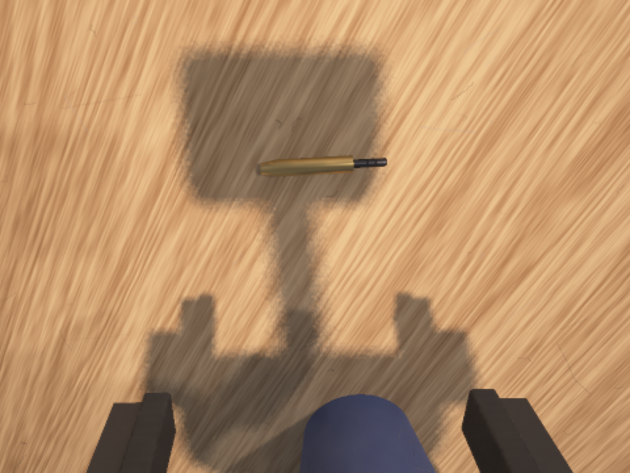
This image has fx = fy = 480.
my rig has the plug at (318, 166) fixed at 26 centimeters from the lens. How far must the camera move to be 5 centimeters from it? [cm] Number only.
21
